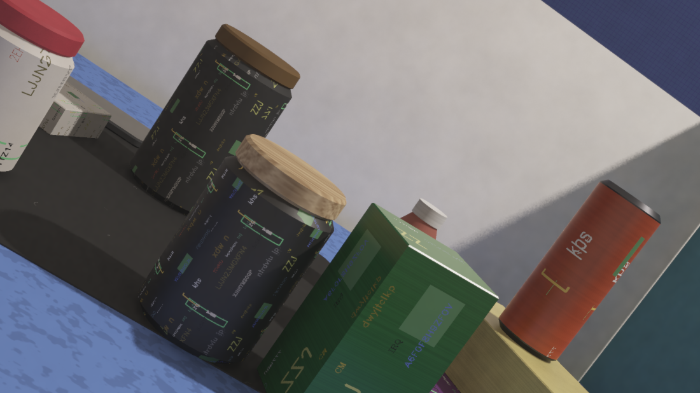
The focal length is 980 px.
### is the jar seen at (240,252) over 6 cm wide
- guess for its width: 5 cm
Yes.

